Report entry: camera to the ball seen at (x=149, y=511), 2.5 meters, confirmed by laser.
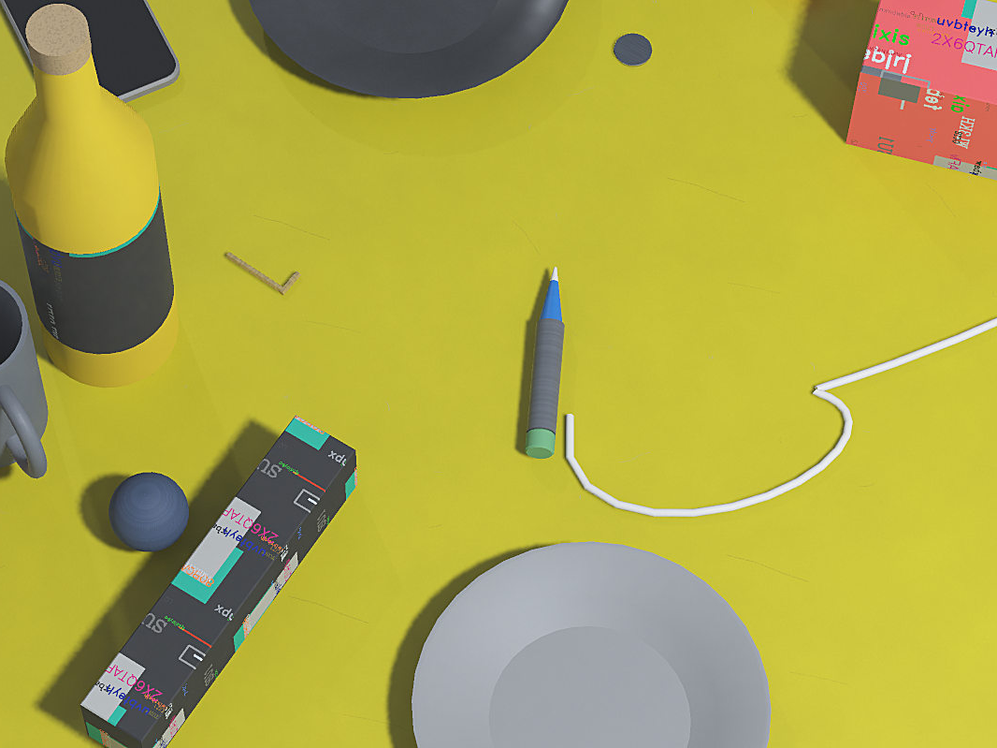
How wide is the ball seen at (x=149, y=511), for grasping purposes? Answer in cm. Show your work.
Distance ≈ 250.0 cm (as stated)
Edges: (120, 540), (176, 484)
Apparent span = sqrt((176 - 120)^2 + (540 - 484)^2) = 79 px
Focal length ≈ 3430 px
Real span = distance * apparent span / focal length = 250.0 * 79 / 3430 = 5.8 cm
